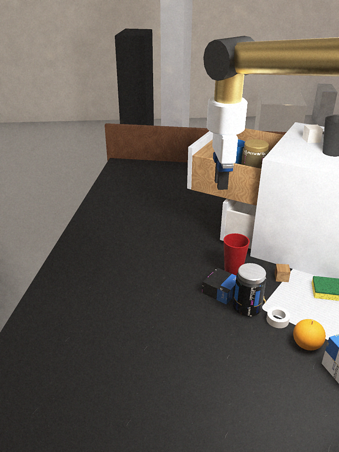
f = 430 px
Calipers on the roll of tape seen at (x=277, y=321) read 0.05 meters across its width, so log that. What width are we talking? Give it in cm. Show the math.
True size ~ 5.0 cm (your figure)
There's nothing to calculate: the width is 5.0 cm.
